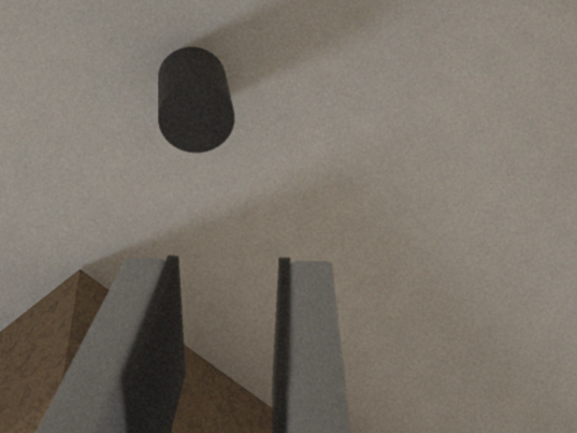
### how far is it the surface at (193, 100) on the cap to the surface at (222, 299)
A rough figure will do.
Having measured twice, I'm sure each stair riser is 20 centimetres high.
8 centimetres

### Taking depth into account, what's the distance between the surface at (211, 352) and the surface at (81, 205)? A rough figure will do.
6 centimetres

